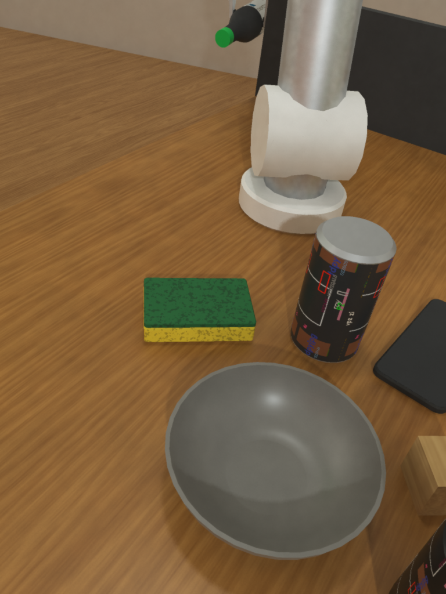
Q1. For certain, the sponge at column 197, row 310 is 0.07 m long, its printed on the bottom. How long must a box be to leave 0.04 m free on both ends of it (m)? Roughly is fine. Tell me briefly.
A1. That would be 0.15 m.

